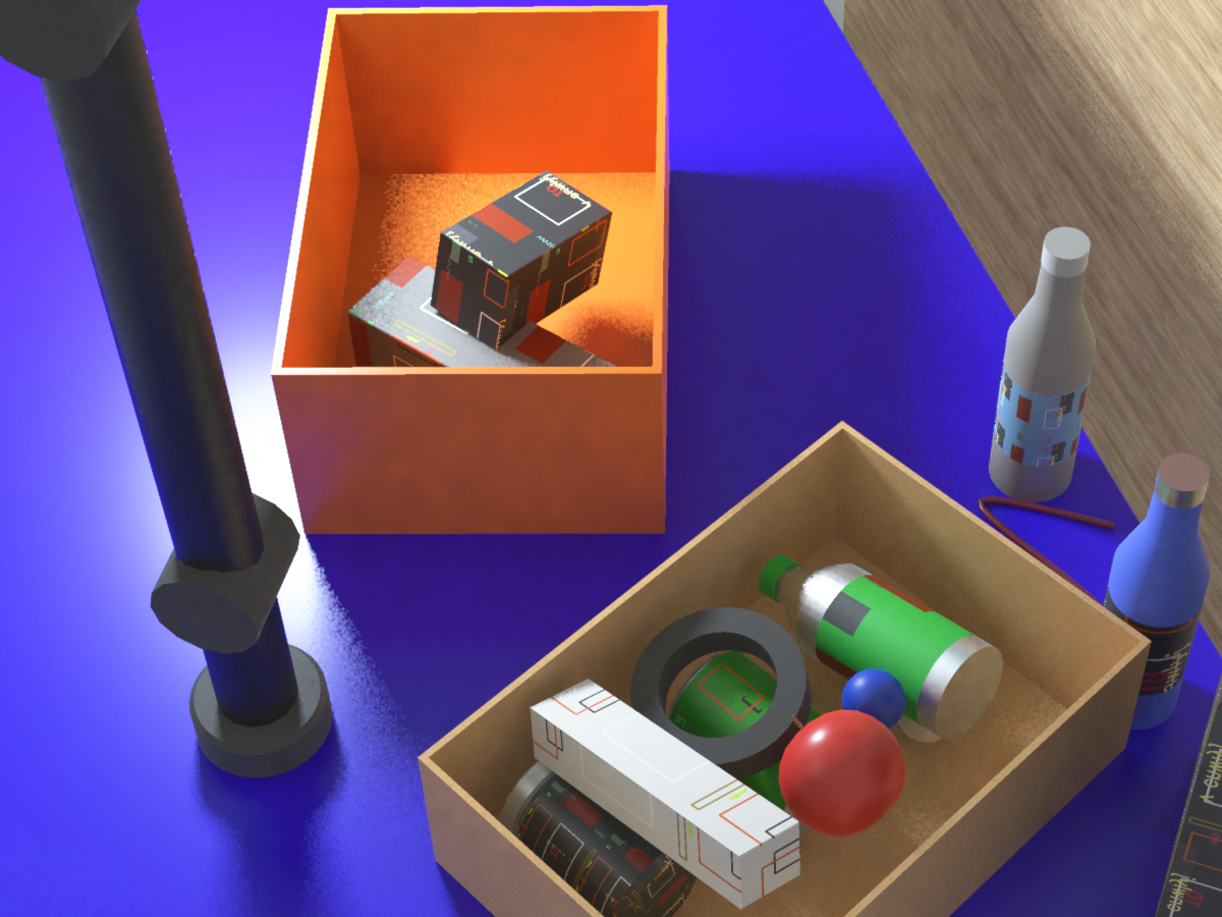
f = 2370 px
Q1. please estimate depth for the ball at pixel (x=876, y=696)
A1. Somewhere near 1.47 m.

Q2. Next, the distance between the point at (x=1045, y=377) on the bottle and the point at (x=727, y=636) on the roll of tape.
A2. Somewhere around 0.29 m.

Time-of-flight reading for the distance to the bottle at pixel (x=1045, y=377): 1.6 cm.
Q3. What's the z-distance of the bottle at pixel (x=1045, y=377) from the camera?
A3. About 1.6 m, going by the photo. Is 1.6 cm a typo?

